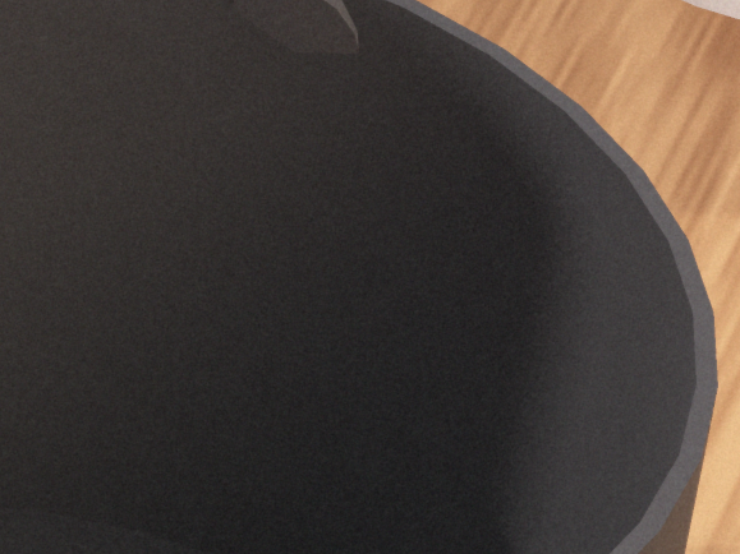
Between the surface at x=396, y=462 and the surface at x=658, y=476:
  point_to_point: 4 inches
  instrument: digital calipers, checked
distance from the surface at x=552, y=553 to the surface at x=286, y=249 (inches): 3
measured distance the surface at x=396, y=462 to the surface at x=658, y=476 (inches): 4
